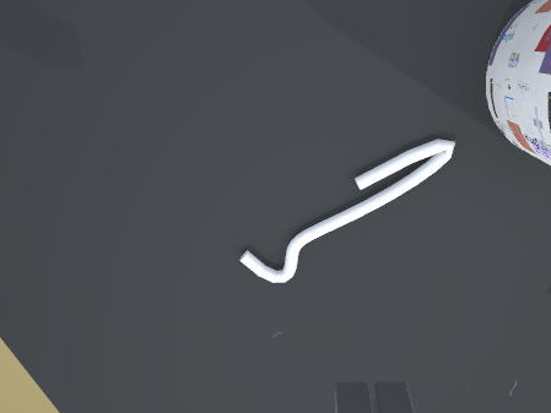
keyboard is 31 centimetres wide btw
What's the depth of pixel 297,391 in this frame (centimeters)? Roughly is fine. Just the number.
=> 26
